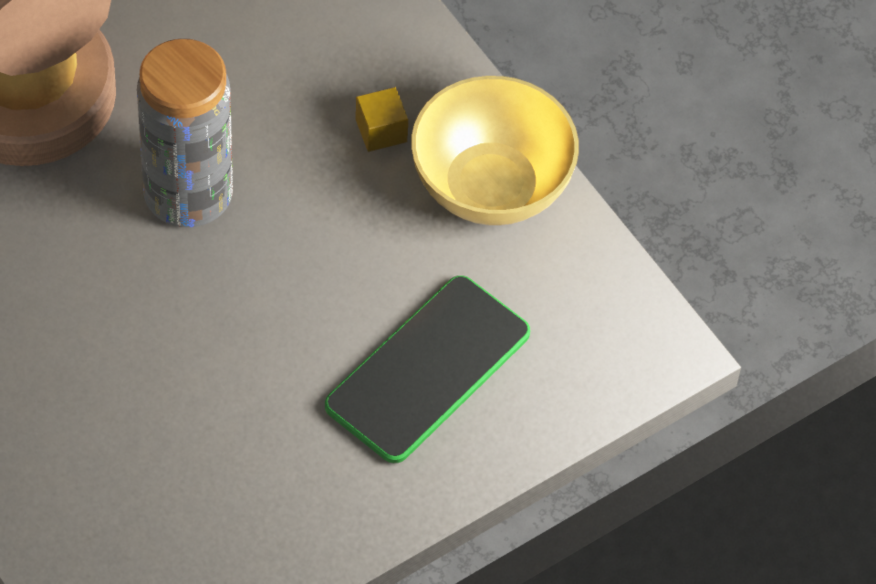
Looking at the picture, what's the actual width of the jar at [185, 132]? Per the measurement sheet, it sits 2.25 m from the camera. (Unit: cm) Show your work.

Depth ≈ 225.0 cm, as given
Edges: (140, 133), (231, 131)
Apparent size = √((231 - 140)² + (133 - 131)²) = 91 px
Focal length ≈ 3200 px
Real size = depth · apparent size / focal length = 225.0 · 91 / 3200 = 6.4 cm
